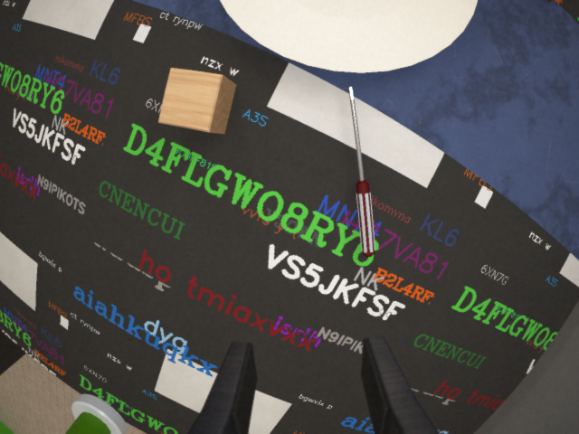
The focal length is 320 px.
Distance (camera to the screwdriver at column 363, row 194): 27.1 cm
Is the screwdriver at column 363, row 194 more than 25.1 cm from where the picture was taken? Yes.
